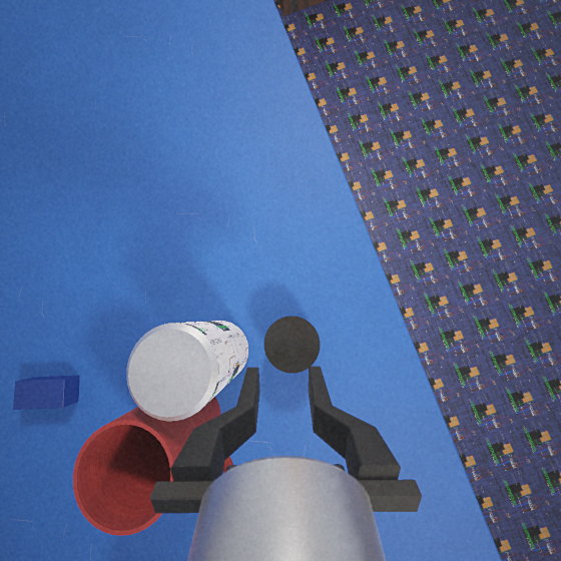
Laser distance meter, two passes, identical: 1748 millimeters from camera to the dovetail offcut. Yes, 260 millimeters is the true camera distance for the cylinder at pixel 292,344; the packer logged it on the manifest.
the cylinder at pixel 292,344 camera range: 260 millimeters
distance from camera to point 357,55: 1337 millimeters
